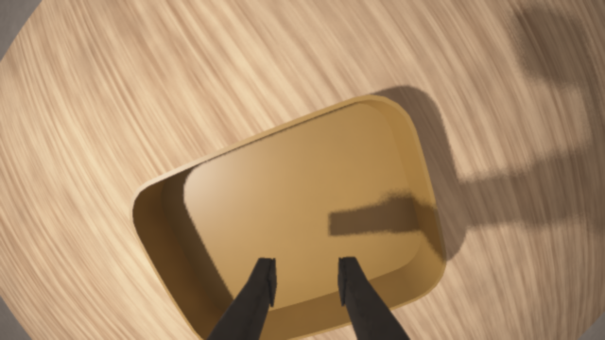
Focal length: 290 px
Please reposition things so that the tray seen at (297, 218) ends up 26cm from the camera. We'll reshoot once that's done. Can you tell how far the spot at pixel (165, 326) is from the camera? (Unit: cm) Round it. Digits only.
24

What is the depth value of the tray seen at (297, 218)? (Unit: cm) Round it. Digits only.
21

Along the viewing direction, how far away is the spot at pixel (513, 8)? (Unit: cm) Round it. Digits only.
18

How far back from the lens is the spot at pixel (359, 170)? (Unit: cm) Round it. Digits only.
21

